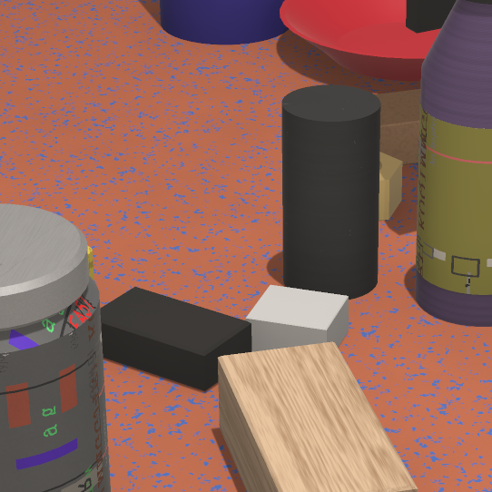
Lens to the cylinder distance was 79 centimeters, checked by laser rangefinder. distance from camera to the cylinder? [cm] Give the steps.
Depth ≈ 79.0 cm (your figure)
There's nothing to calculate: the depth is 79.0 cm.
